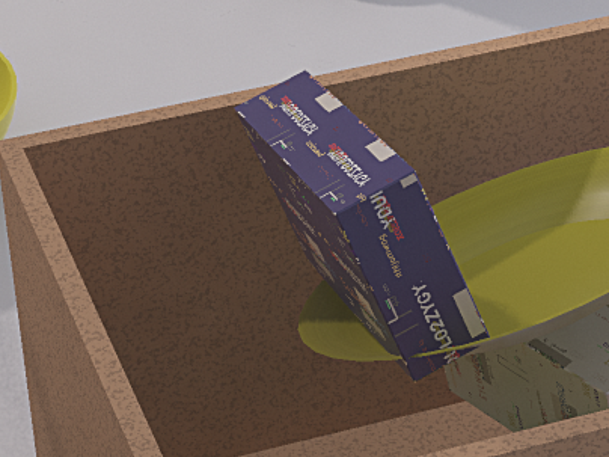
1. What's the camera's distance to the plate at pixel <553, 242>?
124.3 cm.
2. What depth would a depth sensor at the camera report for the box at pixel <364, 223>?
110.1 cm.
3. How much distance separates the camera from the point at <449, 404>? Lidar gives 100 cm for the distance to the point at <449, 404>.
100 cm.
